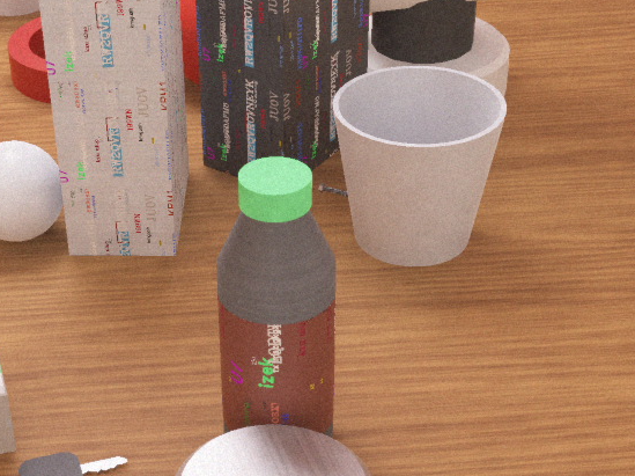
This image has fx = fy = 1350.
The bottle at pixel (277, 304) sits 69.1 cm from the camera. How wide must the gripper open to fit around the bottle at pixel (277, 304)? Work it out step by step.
Depth = 69.1 cm (your figure)
Endpoints: (217, 296), (334, 298)
Apparent size = sqrt((334 - 217)**2 + (298 - 296)**2) = 117 px
True size = depth * apparent size / focal length = 69.1 * 117 / 1350 = 6.0 cm
